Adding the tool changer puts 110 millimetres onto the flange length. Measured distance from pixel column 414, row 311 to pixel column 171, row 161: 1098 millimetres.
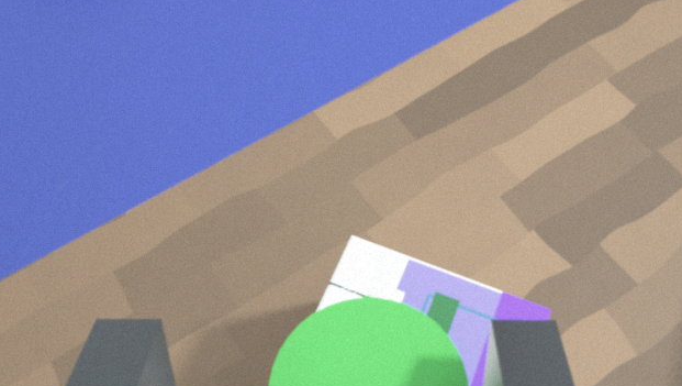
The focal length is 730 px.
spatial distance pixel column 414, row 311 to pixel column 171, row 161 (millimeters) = 1098
